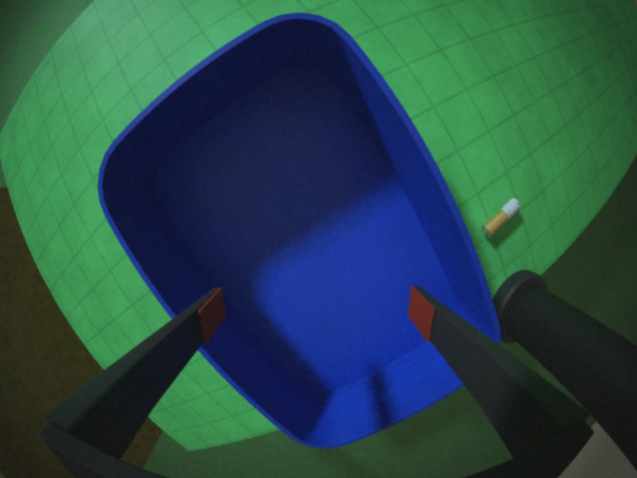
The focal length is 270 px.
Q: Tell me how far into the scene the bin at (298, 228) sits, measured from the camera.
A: approx. 8.9 inches
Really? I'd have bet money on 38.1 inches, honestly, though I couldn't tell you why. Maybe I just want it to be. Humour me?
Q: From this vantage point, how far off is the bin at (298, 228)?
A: approx. 8.9 inches
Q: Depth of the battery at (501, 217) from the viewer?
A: approx. 8.6 inches
